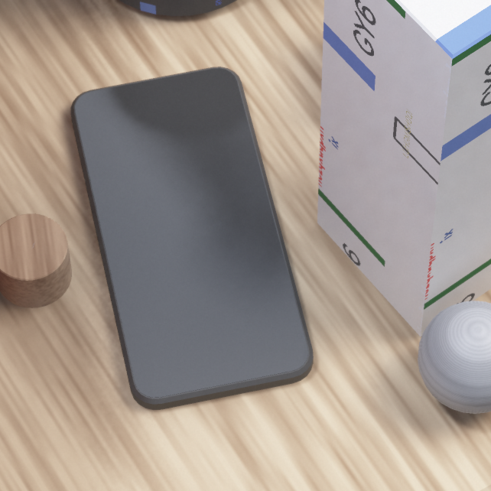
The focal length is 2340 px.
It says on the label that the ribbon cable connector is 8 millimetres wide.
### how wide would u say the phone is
72 millimetres

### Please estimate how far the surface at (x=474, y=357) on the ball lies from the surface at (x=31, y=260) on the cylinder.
177 millimetres

